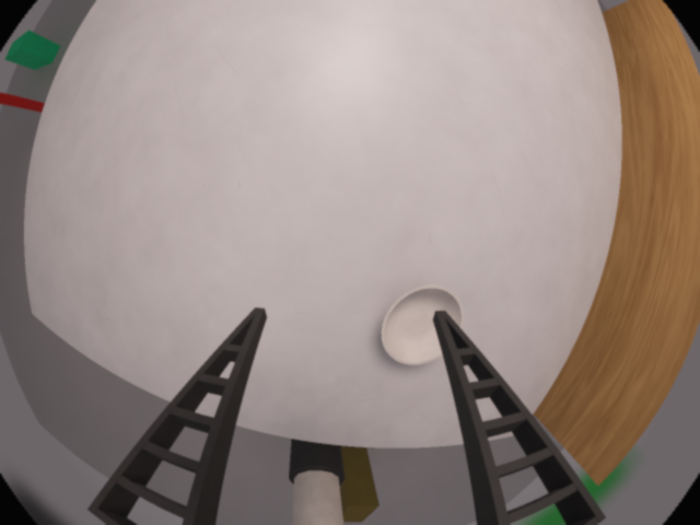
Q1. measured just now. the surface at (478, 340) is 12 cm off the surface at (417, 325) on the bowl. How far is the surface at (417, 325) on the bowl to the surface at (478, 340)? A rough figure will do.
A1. The straight-line distance between the surface at (417, 325) on the bowl and the surface at (478, 340) is 12 cm.

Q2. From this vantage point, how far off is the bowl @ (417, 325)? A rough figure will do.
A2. The bowl @ (417, 325) sits 32 cm from the camera.

